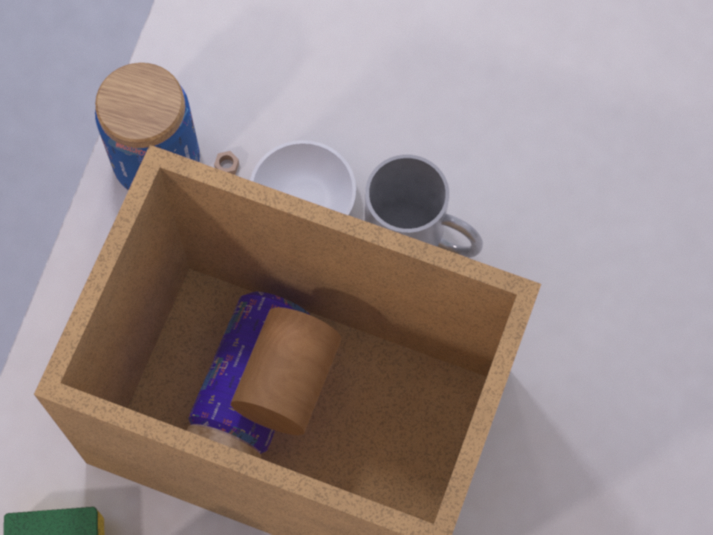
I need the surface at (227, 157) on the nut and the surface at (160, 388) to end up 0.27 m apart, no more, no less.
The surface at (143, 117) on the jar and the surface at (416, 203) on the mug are 0.253 m apart.
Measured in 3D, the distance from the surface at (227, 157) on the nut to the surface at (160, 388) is 0.216 m.
